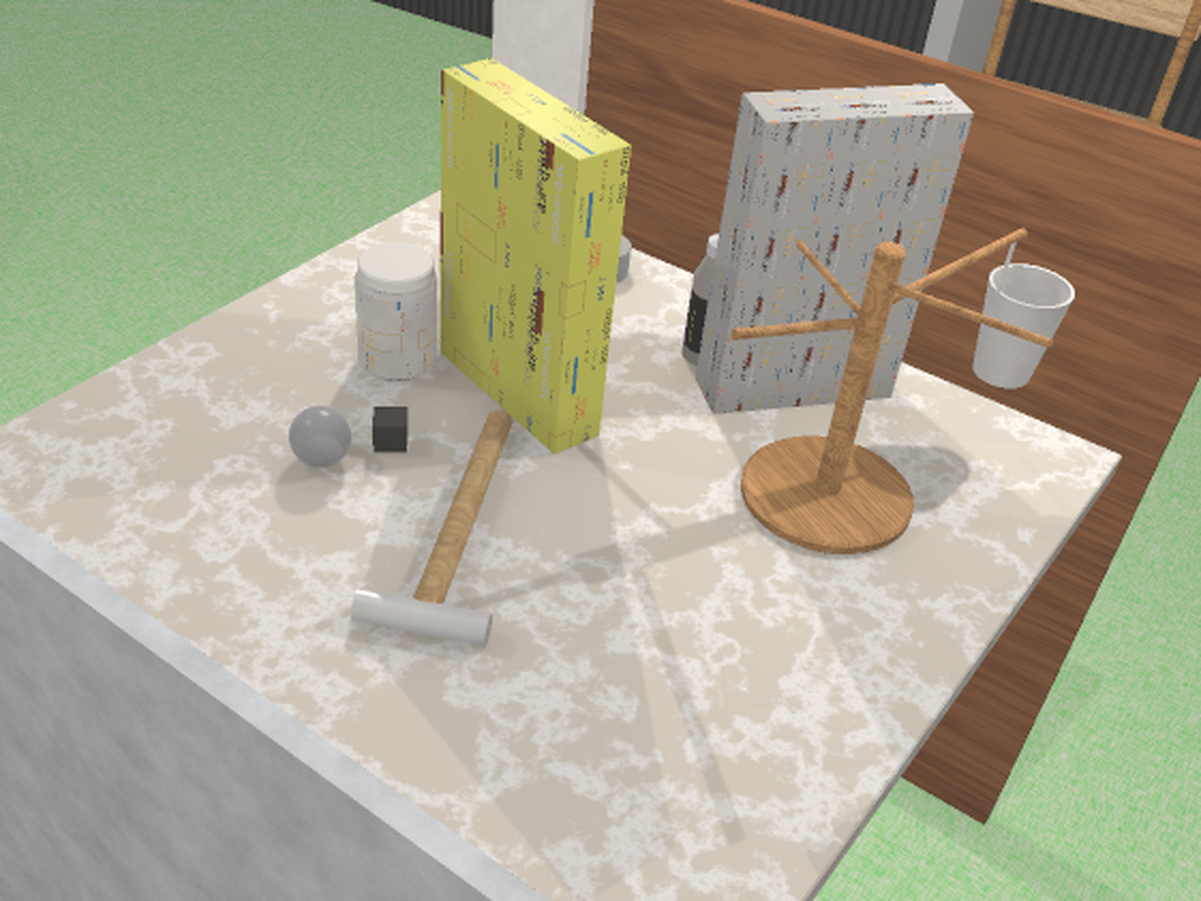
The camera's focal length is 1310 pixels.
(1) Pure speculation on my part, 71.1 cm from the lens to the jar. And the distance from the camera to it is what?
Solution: ~124.2 cm
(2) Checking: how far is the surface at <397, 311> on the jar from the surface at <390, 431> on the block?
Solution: ~12.4 cm
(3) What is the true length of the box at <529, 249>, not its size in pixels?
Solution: ~31.7 cm
